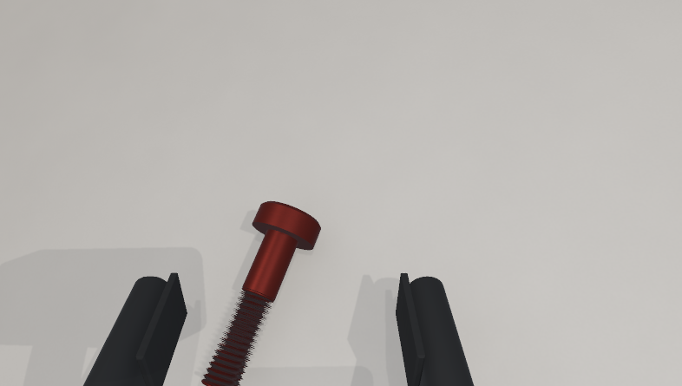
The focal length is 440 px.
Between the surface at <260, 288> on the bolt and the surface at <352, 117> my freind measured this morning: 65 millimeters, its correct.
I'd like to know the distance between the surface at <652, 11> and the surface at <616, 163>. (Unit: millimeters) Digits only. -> 56
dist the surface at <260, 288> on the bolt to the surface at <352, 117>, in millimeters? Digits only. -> 65
